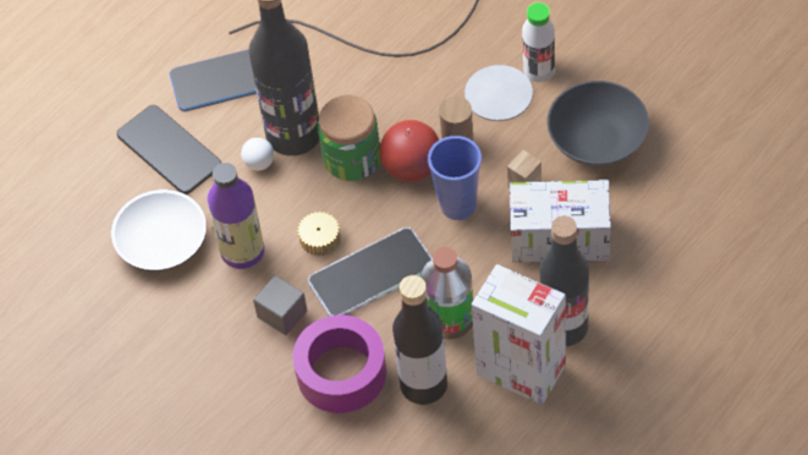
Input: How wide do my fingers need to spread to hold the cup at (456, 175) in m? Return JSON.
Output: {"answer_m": 0.06}
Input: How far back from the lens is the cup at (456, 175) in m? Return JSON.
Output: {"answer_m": 2.92}
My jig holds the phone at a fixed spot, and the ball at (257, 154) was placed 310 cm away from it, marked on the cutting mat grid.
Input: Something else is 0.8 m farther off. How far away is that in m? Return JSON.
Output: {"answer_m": 3.9}
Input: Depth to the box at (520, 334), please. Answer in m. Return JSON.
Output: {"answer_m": 2.79}
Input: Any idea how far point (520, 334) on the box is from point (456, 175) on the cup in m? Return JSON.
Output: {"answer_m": 0.36}
